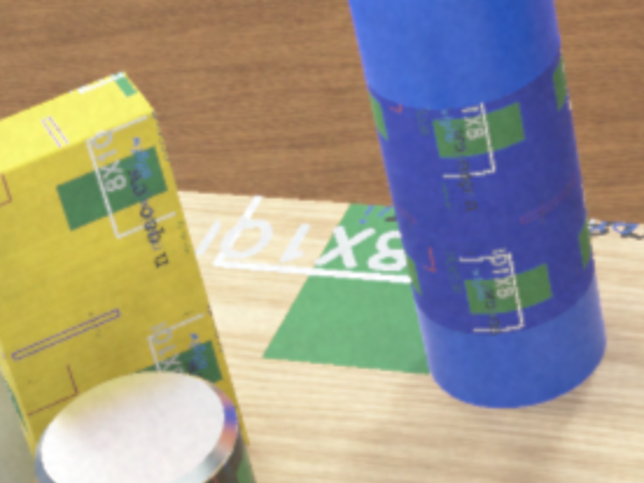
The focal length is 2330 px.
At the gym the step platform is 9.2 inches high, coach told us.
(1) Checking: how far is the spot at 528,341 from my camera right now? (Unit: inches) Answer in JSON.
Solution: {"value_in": 37}
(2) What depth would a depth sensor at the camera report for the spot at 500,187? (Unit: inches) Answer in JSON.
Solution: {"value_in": 35.2}
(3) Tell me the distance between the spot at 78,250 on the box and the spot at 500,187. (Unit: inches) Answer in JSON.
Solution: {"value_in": 6.4}
